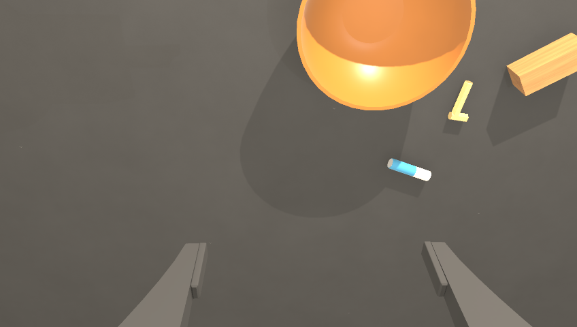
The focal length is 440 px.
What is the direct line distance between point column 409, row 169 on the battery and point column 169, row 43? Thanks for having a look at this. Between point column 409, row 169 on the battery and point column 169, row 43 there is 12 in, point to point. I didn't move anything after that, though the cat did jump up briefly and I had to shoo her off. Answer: I'll go with the given 12 in.
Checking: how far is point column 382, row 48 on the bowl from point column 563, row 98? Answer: I get 8.7 in.
